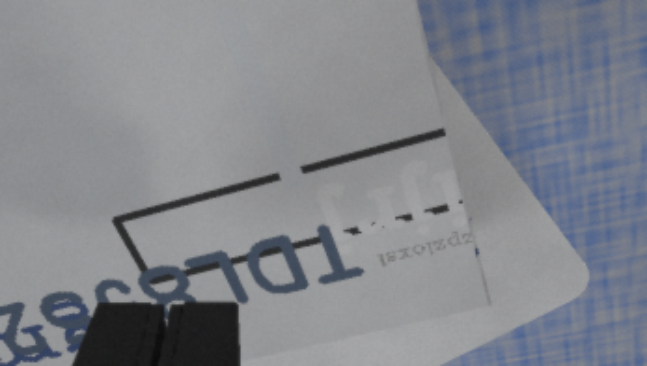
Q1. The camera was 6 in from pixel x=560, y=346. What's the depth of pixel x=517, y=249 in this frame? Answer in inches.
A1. 5.3

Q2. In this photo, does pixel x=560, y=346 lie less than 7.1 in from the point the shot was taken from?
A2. Yes.

